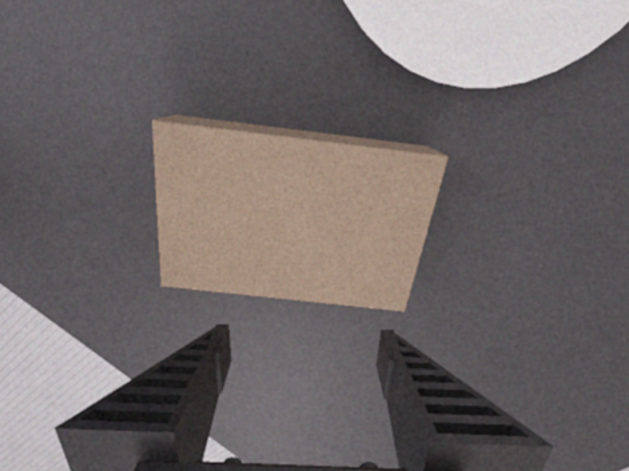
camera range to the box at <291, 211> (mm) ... 257
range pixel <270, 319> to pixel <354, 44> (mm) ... 243
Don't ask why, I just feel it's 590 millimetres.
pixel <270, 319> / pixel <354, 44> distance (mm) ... 243
